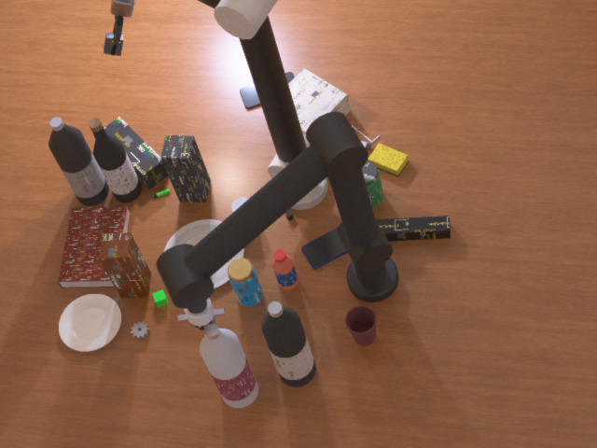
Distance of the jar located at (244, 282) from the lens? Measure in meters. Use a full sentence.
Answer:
The jar located at (244, 282) is at a depth of 3.03 metres.
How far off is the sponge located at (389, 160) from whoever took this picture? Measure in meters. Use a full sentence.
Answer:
The range from the camera to the sponge located at (389, 160) is 3.25 metres.
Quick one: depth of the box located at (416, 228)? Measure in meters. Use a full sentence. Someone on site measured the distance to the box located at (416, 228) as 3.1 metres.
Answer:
The distance between the lens and the box located at (416, 228) is 3.1 metres.
